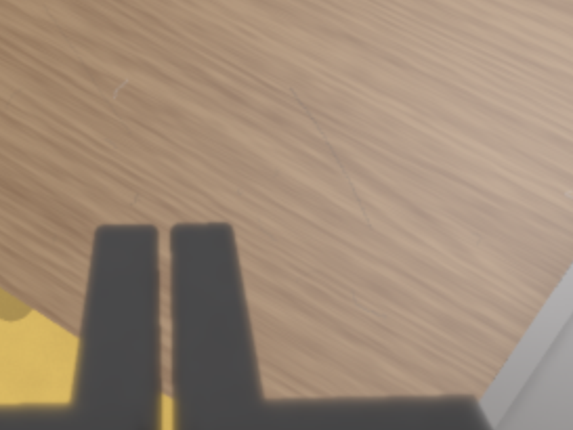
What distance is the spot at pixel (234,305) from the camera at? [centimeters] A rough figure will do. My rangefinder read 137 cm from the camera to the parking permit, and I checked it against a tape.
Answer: About 9 cm.
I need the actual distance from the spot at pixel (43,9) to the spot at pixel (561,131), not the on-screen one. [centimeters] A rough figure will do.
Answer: About 17 cm, straight-line.
